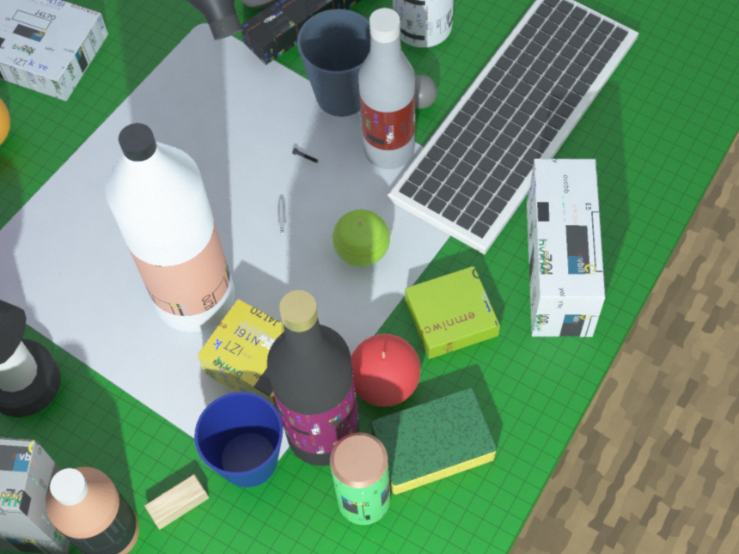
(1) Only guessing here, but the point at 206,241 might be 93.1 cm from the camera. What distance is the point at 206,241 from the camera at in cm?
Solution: 118.6 cm.
